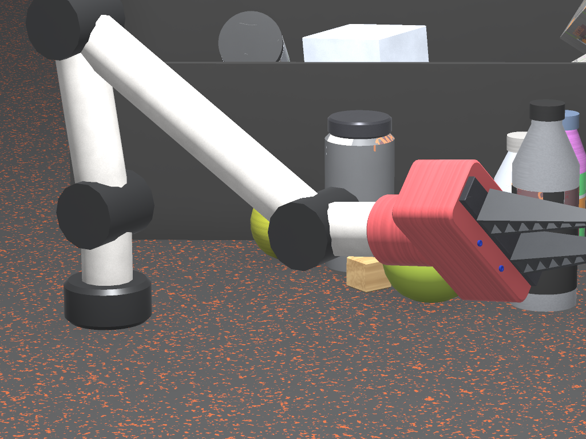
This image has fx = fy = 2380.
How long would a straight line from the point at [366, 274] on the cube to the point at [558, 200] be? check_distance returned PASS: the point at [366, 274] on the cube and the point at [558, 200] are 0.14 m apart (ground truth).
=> 0.14 m
